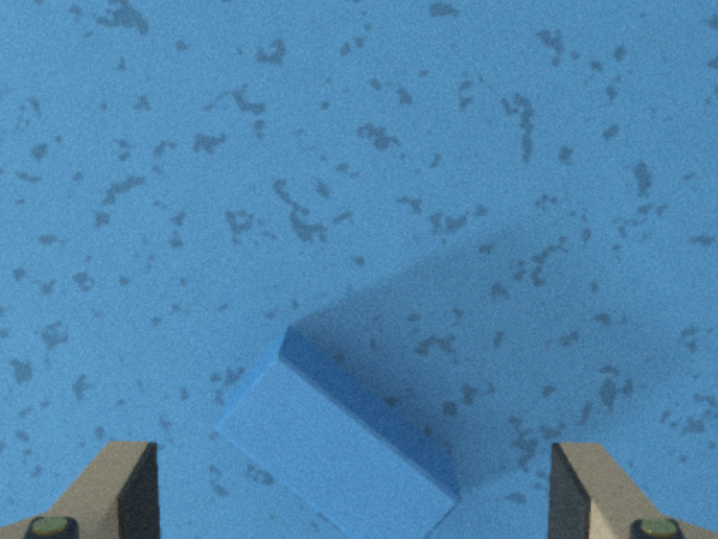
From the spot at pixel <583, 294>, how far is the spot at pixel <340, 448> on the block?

Around 3.4 inches.

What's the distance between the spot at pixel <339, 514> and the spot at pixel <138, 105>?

Around 5.1 inches.

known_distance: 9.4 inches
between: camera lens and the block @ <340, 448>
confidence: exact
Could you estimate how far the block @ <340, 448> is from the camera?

9.4 inches.

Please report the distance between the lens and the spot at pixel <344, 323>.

Around 10.5 inches.

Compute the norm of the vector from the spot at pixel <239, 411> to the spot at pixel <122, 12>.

Around 4.6 inches.

